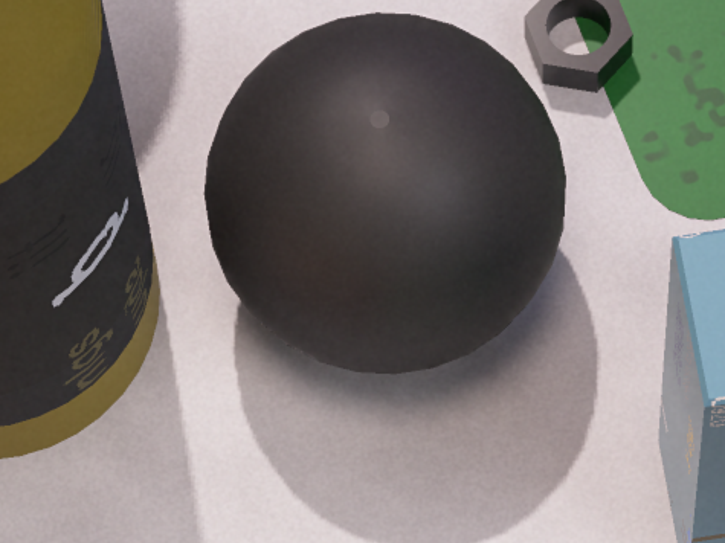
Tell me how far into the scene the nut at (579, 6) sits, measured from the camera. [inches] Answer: about 29.8 inches
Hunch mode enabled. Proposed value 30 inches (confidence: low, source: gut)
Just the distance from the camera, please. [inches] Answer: about 29.8 inches
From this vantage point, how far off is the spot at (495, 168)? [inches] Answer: about 27.4 inches
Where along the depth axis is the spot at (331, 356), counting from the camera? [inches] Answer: about 28 inches
